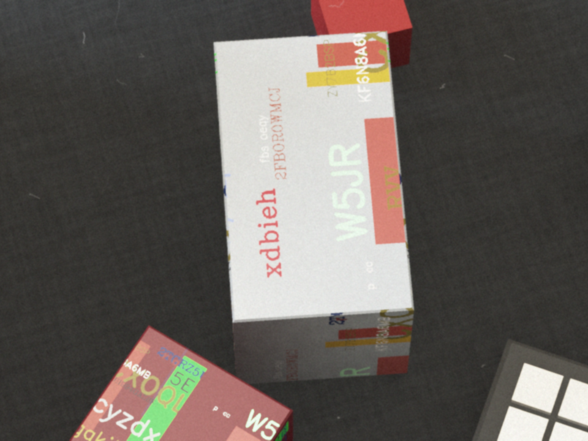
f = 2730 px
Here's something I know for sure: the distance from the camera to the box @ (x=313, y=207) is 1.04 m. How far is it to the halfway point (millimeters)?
520 millimeters.
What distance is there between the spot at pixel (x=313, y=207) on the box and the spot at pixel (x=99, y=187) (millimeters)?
~120 millimeters.
